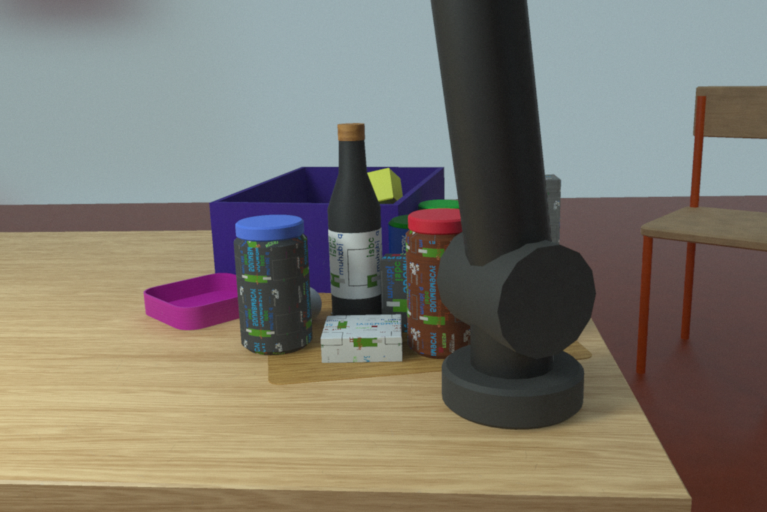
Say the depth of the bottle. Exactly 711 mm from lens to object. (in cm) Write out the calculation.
Distance from the camera ≈ 71.1 cm (your figure)
So the depth is 71.1 cm.
